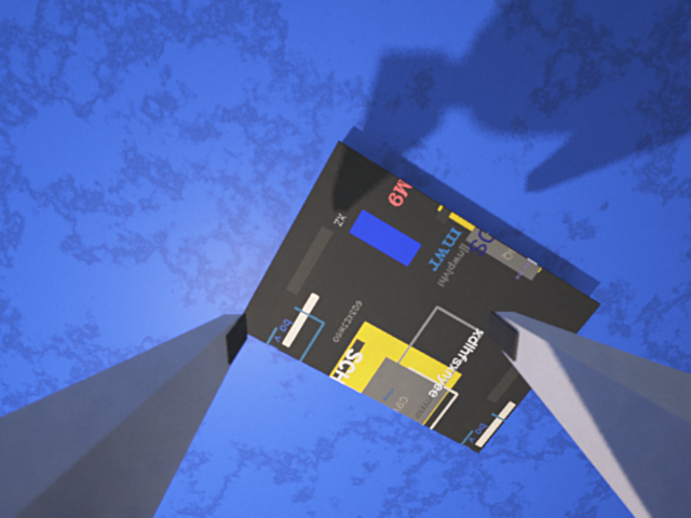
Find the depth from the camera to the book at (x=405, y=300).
221 mm
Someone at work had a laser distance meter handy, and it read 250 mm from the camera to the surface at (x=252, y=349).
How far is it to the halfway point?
125 mm
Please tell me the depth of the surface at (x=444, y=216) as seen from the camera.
203 mm
